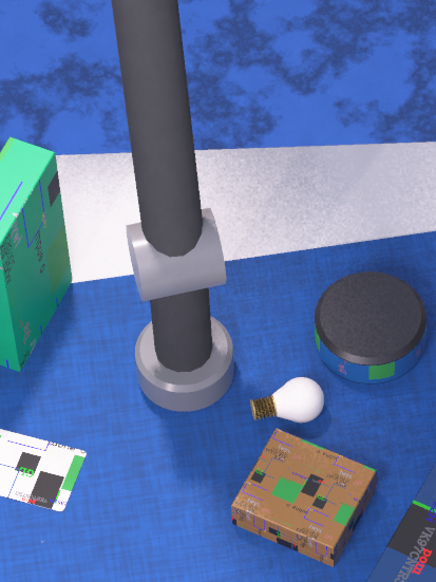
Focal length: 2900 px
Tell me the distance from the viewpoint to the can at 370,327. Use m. ~2.19 meters
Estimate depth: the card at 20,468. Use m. ~2.17 meters
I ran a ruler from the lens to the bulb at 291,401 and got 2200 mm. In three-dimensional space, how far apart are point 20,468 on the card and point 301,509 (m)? ~0.22 meters
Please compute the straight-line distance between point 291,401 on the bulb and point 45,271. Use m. ~0.22 meters
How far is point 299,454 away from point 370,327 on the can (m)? ~0.12 meters
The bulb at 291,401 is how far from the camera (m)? 2.2 meters
